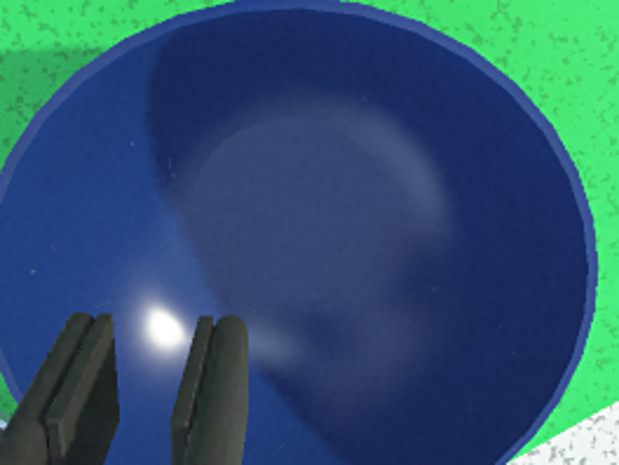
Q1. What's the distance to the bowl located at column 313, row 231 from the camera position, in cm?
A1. Around 32 centimeters.

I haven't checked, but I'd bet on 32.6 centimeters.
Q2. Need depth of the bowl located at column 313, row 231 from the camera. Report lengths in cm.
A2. That's 32 centimeters.

